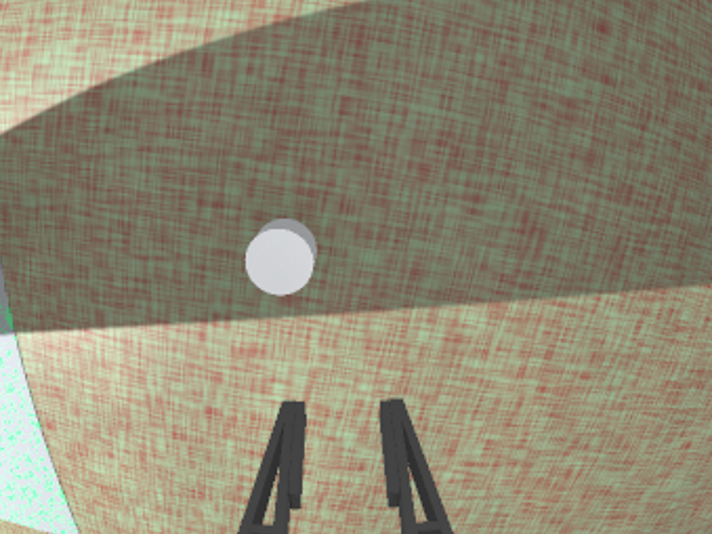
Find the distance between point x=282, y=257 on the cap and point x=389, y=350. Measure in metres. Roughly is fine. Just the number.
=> 0.07
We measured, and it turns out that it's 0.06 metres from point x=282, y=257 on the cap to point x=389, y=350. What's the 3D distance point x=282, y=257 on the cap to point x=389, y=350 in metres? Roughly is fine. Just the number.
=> 0.06
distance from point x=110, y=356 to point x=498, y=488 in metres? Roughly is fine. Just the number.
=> 0.19
